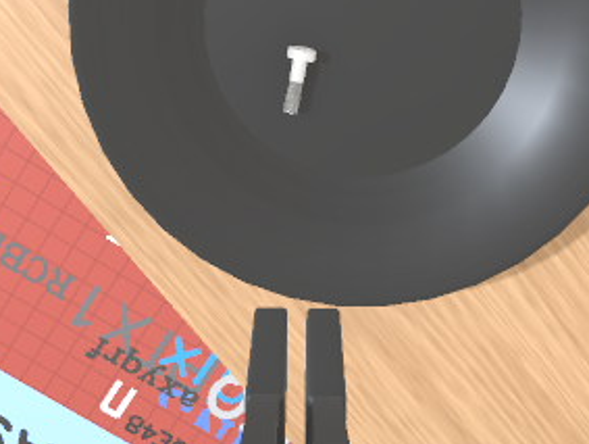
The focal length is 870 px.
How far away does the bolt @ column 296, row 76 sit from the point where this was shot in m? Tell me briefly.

The bolt @ column 296, row 76 has a depth from the camera of 0.288 metres.

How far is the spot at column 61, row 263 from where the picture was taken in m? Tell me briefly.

Measured from the camera, the spot at column 61, row 263 is 0.329 metres away.

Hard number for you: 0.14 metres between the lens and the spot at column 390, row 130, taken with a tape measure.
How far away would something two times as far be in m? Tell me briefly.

It works out to 0.28 metres.

